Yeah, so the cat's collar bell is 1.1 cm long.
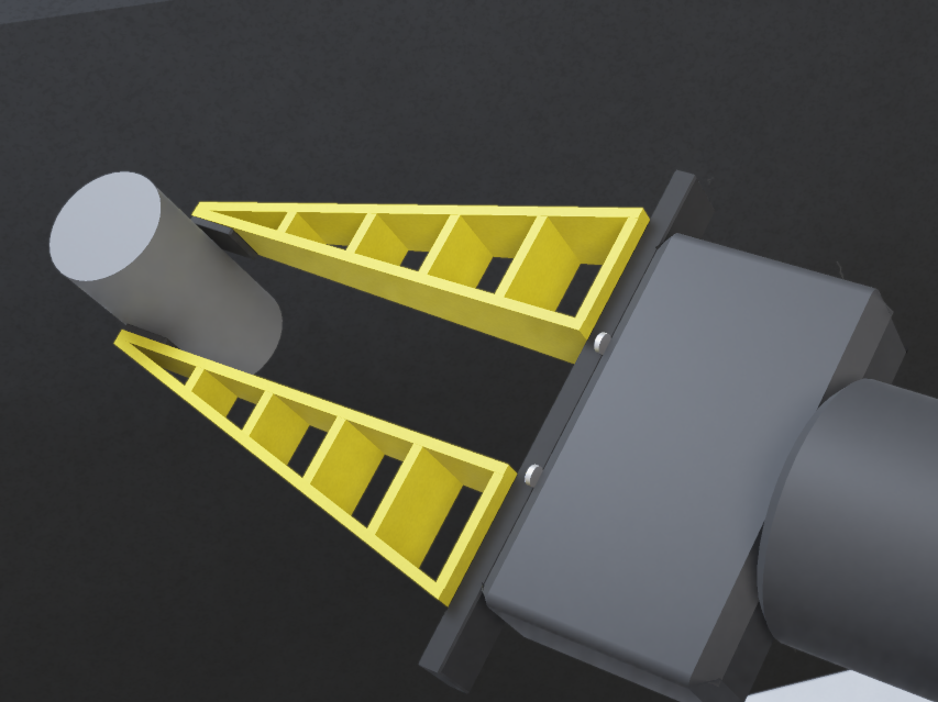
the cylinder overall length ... 6.5 cm
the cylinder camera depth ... 43.3 cm
